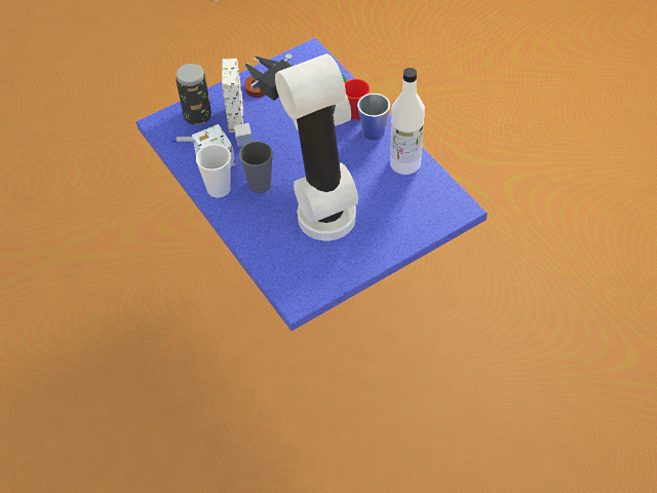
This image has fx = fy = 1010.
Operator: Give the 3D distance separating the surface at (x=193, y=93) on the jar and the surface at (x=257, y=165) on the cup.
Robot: 29 centimetres
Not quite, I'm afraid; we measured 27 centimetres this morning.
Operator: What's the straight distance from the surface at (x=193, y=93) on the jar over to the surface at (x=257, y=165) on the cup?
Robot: 27 centimetres
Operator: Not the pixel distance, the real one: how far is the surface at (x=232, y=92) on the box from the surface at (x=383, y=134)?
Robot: 36 centimetres
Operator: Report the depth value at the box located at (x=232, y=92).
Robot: 227 centimetres
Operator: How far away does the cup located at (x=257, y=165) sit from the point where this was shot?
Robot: 217 centimetres
